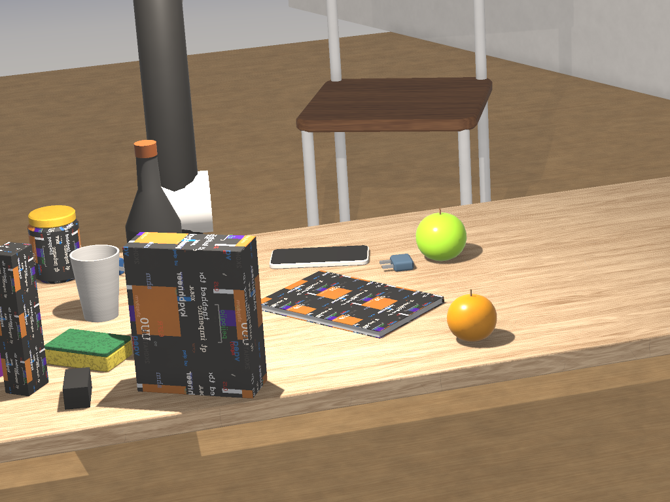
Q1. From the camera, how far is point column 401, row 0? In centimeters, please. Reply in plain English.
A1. The depth is 712 cm.

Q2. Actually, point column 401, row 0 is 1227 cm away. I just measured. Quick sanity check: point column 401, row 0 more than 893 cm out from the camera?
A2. Yes

